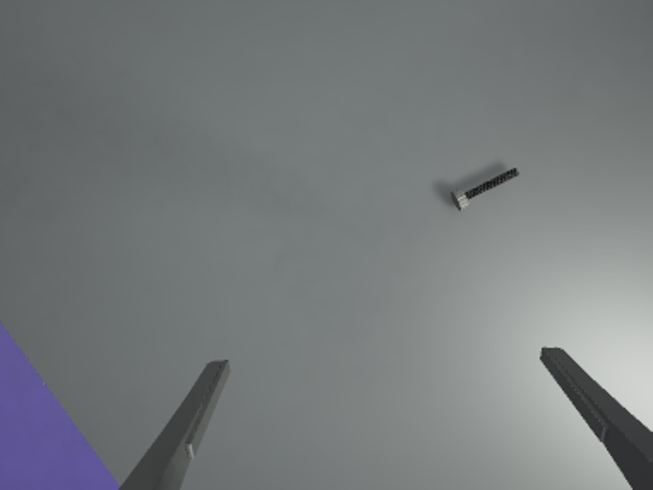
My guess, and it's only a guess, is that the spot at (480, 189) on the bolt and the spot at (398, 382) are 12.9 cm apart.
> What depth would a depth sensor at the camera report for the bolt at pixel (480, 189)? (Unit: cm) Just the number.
21.2
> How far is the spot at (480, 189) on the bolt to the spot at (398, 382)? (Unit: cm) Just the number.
12.2
